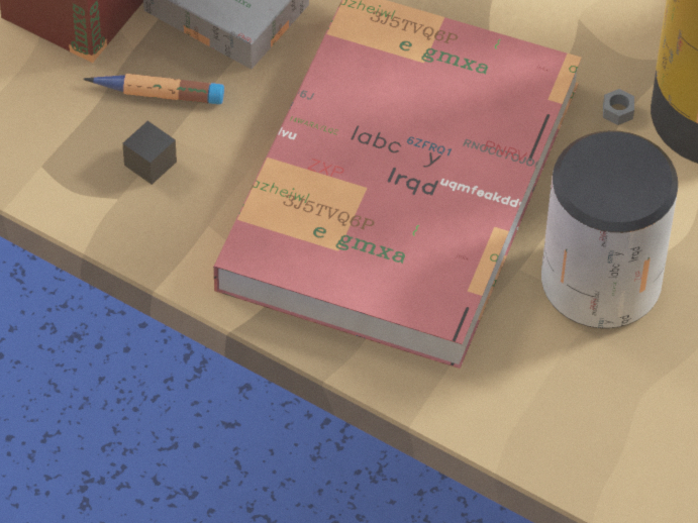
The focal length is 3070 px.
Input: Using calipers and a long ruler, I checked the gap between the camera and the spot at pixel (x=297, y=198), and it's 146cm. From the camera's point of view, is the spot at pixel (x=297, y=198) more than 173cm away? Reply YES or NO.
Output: NO
